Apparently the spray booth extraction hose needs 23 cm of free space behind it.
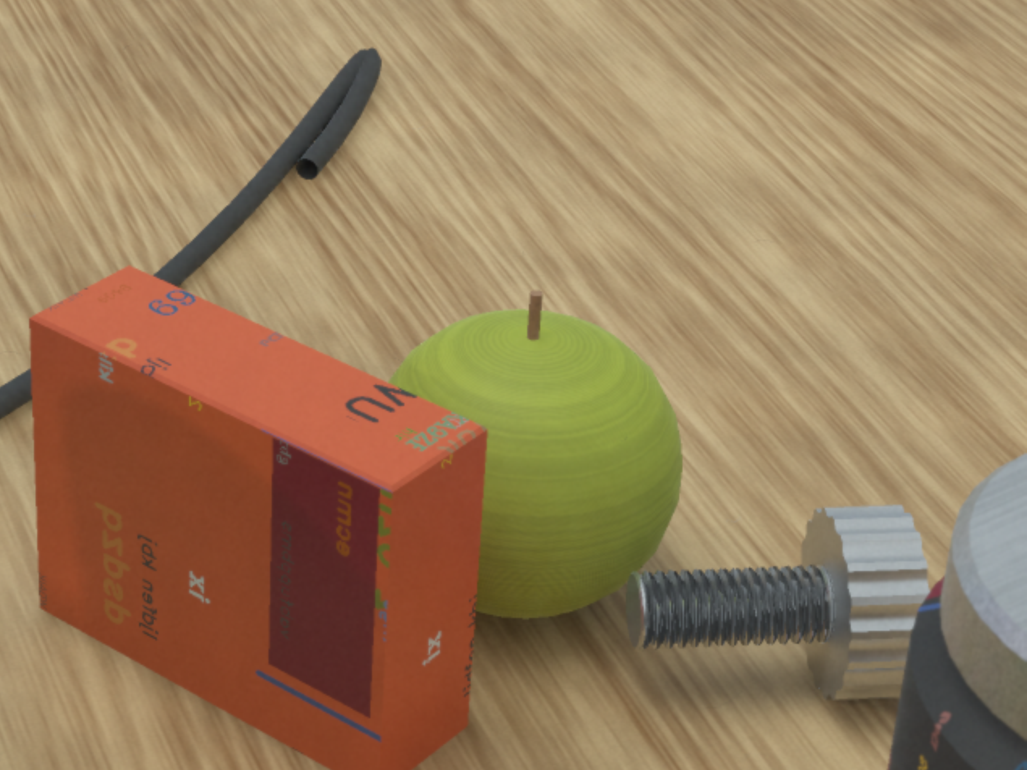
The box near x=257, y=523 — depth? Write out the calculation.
Physical size ≈ 9.6 cm
Edge pixels: (34, 430), (473, 630)
Size in the image = √((473 − 34)² + (630 − 430)²) = 482 px
Focal length ≈ 2740 px
Depth = focal length × physical size ÷ size in the image = 2740 × 9.6 ÷ 482 = 54.6 cm
